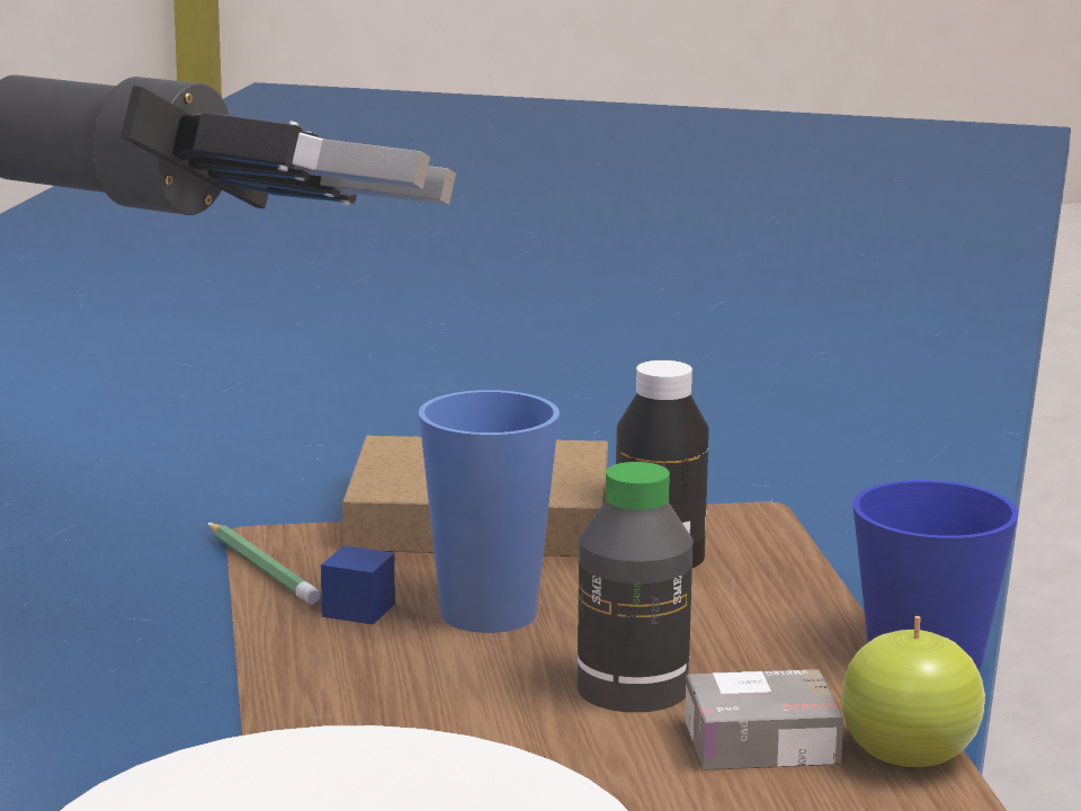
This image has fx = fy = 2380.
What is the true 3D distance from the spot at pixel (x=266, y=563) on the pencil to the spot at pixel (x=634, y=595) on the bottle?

~25.9 cm

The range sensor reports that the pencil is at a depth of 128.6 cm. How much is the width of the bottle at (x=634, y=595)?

~5.3 cm

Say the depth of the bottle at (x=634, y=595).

~111.3 cm

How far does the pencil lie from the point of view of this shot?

128.6 cm

